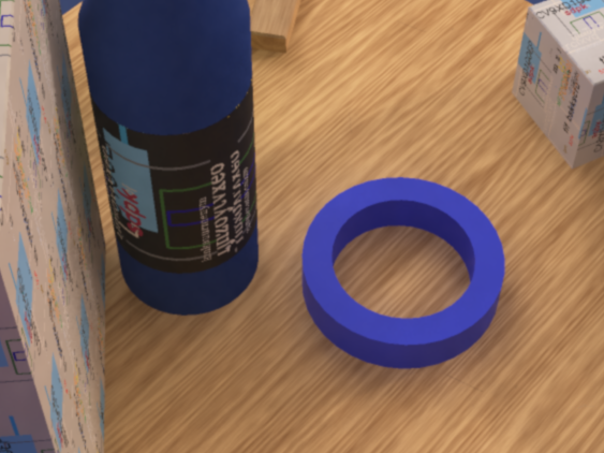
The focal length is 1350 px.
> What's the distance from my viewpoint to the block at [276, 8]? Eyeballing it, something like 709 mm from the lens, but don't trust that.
Somewhere near 838 mm.
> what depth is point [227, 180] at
Maybe 646 mm.
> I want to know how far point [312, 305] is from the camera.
The camera is 711 mm from point [312, 305].
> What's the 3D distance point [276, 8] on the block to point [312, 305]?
Close to 218 mm.
